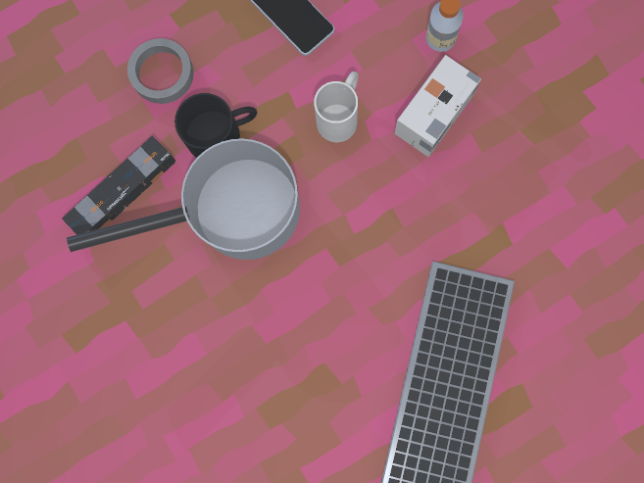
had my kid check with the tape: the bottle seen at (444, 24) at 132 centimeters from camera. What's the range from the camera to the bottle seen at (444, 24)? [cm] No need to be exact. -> You said it's 132 centimeters.
